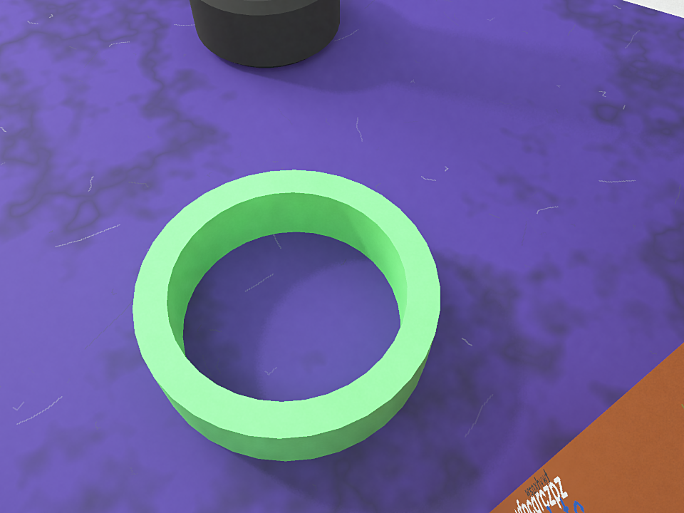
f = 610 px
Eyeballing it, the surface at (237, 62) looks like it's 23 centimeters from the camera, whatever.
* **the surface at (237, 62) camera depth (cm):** 28
